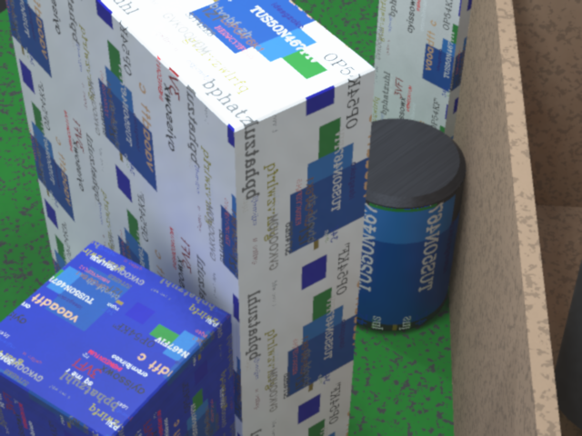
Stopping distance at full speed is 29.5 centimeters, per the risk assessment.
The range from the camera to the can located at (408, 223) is 65.9 centimeters.
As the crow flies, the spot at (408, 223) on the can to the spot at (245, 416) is 17.6 centimeters.
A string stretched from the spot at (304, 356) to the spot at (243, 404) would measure 3.4 centimeters.
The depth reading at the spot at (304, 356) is 52.9 centimeters.
